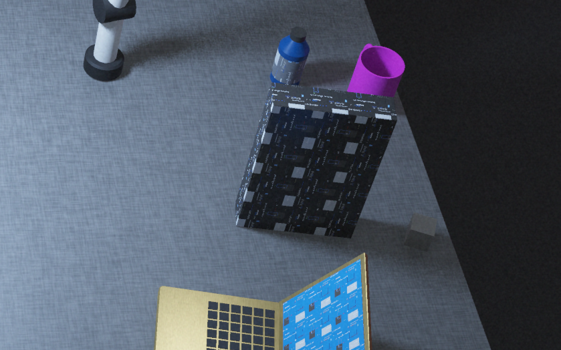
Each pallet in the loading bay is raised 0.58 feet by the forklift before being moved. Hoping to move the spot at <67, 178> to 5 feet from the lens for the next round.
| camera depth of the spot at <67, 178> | 8.6 feet. |
